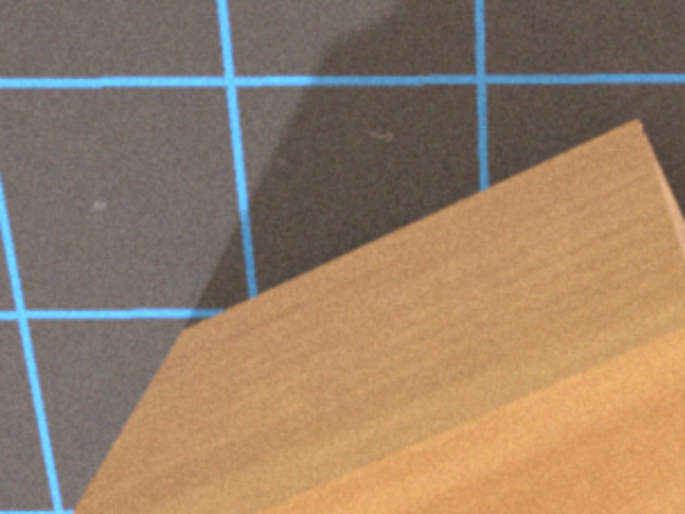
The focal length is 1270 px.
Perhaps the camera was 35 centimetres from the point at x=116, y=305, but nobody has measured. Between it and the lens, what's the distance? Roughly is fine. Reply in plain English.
That's 22 centimetres.
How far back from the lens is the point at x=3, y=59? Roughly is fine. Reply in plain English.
It's 21 centimetres away.
